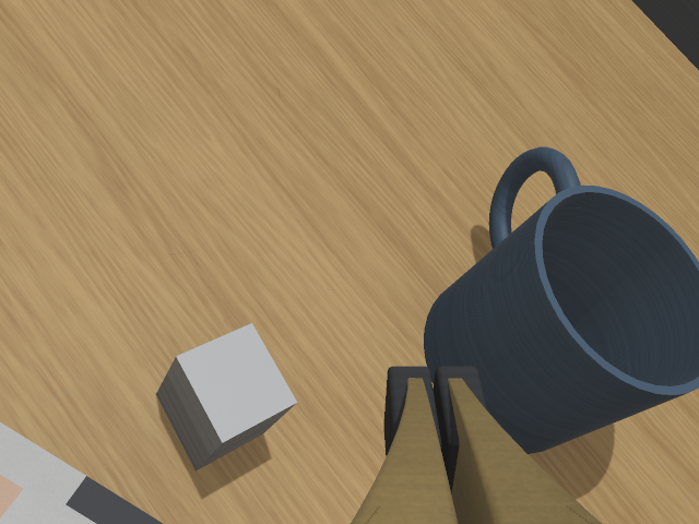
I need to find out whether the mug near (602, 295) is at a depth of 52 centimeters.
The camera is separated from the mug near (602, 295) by 29.5 centimeters.
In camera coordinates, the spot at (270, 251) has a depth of 27.9 centimeters.
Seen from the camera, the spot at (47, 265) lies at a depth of 24 centimeters.
